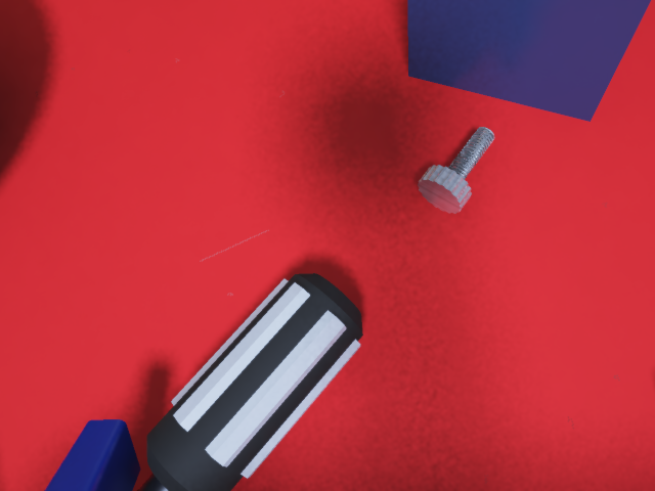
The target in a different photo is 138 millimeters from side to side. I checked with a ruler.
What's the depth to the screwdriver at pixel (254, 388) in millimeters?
97 millimeters
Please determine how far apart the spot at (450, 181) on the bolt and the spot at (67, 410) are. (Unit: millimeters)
103 millimeters
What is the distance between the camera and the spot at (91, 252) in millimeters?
138 millimeters
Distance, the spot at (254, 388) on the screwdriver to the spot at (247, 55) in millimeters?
104 millimeters
